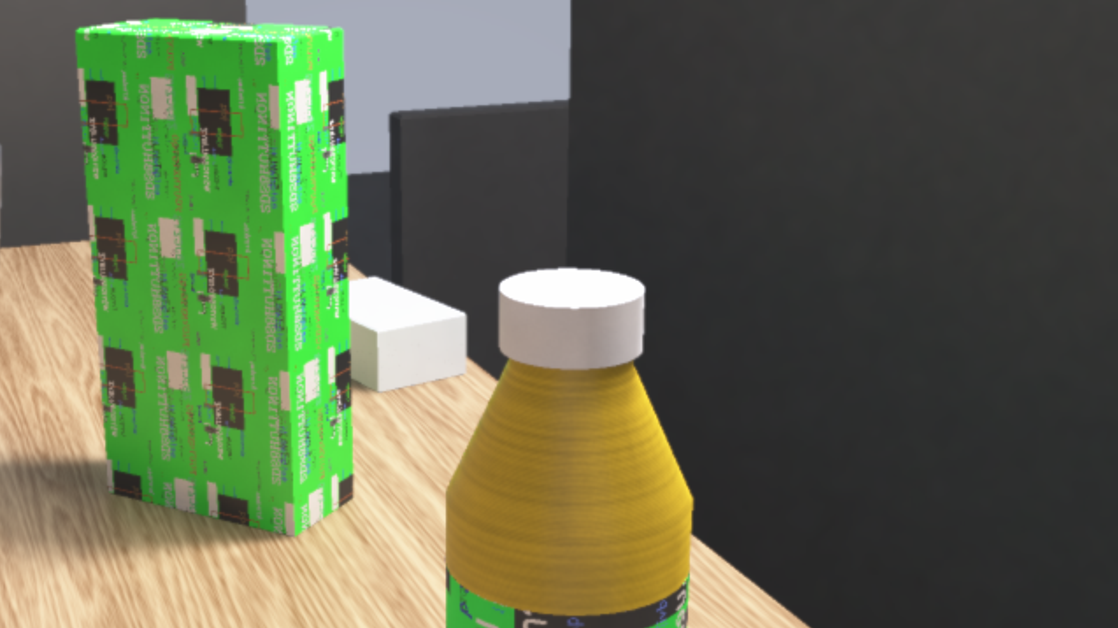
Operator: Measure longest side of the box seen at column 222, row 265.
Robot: 18.4 cm
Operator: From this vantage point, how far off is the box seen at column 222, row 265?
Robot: 56.1 cm
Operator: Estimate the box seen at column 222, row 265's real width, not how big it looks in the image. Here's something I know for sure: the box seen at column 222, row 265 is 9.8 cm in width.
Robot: 9.8 cm
